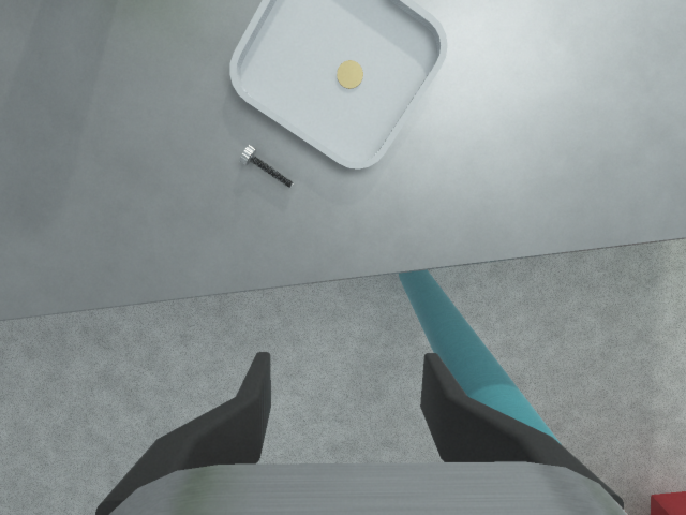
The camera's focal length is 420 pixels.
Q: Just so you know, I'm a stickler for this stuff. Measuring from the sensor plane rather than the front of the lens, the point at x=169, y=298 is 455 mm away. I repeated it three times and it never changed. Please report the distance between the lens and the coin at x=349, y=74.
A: Approximately 400 mm
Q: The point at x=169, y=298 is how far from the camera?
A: 455 mm
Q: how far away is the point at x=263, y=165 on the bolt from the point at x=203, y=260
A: Approximately 120 mm
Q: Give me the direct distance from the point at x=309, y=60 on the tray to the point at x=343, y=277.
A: Approximately 216 mm
